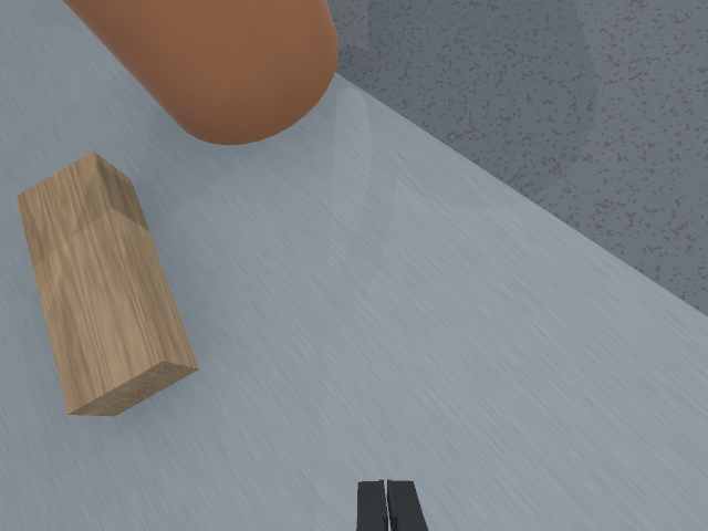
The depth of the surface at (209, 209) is 211 mm.
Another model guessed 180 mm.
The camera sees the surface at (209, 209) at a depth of 211 mm.
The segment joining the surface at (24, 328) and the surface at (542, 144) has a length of 234 mm.
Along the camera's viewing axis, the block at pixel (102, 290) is 179 mm out.
